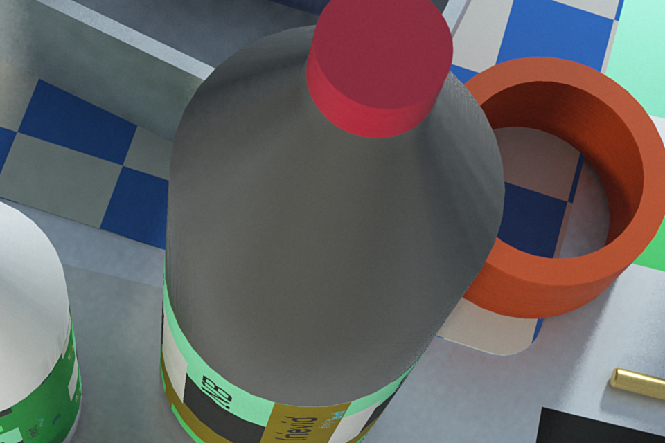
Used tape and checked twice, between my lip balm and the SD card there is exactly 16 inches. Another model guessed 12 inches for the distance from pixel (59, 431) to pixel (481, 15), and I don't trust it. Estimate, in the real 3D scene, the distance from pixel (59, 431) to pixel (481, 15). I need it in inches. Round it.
10
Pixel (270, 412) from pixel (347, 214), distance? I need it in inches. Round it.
5
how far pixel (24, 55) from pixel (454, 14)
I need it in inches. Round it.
7
